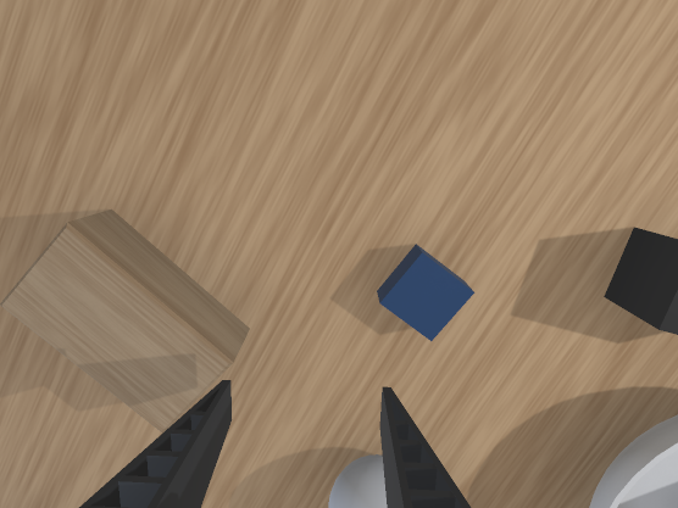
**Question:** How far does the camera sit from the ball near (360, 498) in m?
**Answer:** approximately 0.204 meters

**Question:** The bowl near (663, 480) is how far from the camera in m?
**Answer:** approximately 0.24 meters

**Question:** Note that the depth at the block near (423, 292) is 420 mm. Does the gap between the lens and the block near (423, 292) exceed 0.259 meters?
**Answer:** yes

